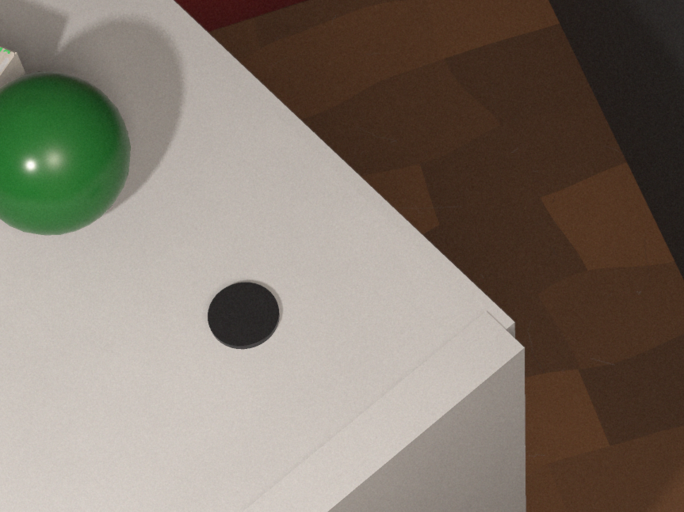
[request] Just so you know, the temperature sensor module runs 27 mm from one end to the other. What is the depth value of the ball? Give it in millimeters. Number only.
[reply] 486
